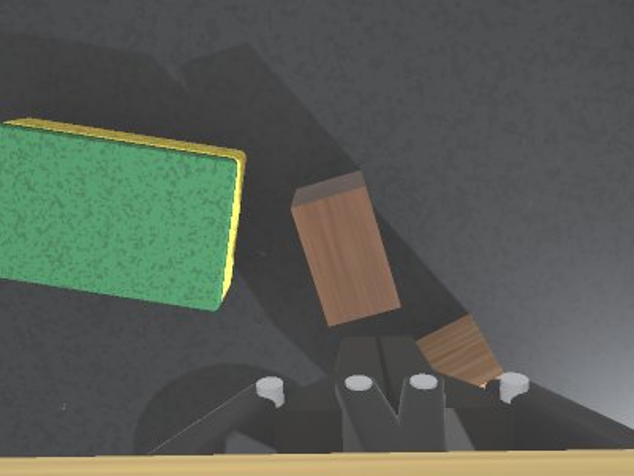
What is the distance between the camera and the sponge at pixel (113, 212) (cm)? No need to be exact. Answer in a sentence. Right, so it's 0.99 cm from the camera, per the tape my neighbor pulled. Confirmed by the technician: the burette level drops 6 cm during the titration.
That 0.99 cm doesn't fit this picture. I'd estimate 23 cm.
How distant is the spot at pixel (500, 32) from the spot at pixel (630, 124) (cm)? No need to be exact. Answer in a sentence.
My estimate is 6 cm.
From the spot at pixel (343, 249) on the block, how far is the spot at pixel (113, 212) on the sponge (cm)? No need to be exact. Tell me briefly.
9 cm or so.
